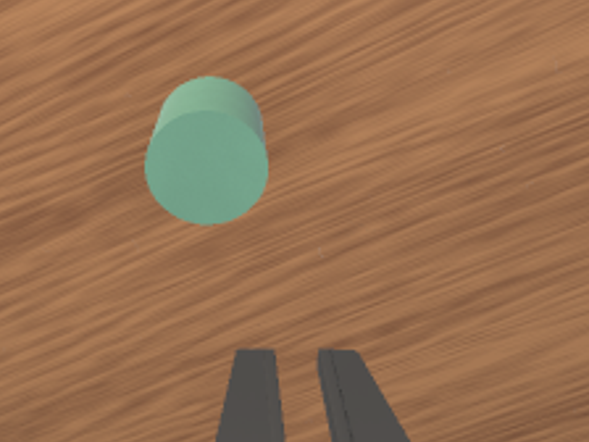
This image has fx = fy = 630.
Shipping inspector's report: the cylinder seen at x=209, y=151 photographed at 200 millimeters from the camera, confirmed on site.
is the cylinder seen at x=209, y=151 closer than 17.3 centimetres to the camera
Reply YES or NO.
NO
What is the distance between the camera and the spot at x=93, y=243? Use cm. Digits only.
25.8
